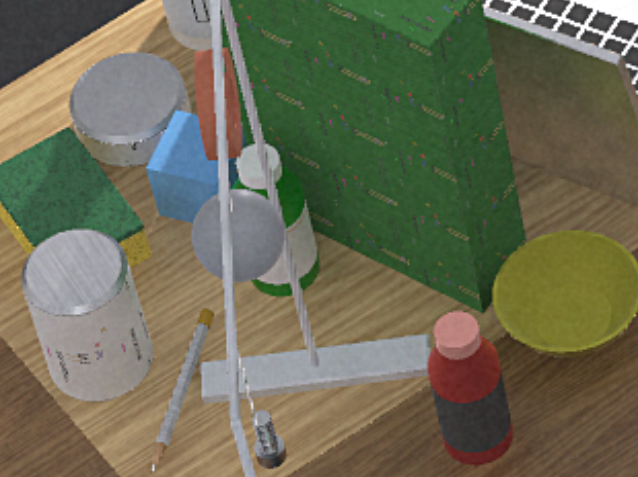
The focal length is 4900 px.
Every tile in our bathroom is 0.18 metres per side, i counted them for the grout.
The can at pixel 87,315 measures 0.07 metres across.
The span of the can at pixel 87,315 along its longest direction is 0.12 metres.
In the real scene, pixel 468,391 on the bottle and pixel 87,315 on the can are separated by 0.27 metres, point to point.
